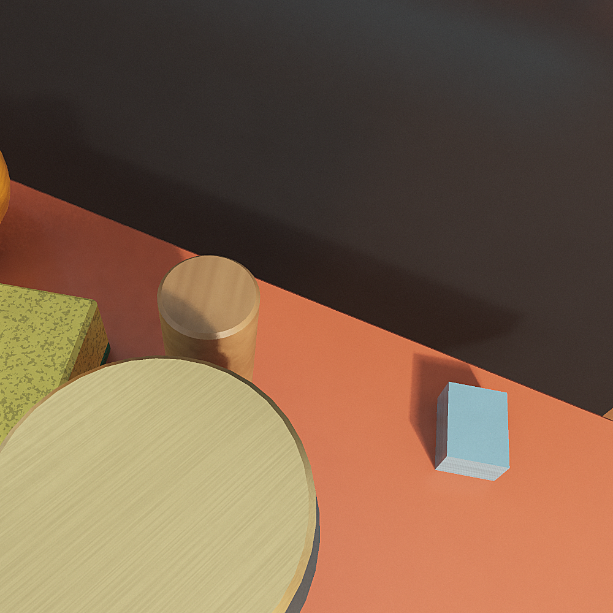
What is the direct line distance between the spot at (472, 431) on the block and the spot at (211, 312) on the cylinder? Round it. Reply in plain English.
roughly 5 in
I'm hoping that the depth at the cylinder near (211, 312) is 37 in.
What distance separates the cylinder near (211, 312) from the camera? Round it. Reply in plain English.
Somewhere near 8 in.
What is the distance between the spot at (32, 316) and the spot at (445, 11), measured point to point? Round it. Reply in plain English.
I'd say 11 in.
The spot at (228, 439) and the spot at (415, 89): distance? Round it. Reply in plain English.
Approximately 13 in.
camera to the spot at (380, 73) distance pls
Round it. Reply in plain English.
Depth: 16 in.
